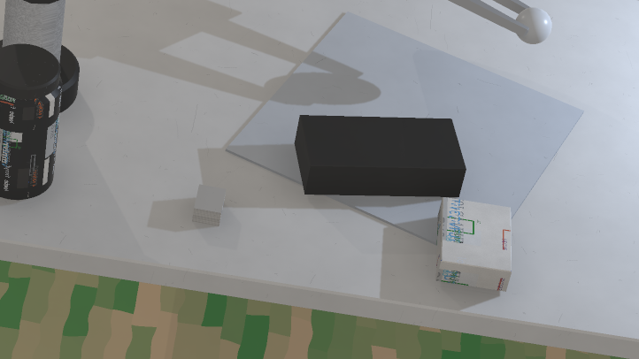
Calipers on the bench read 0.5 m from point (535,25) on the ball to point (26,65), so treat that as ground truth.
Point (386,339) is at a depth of 2.67 m.
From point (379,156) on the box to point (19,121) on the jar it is 0.34 m.
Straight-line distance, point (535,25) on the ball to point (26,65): 0.5 m.
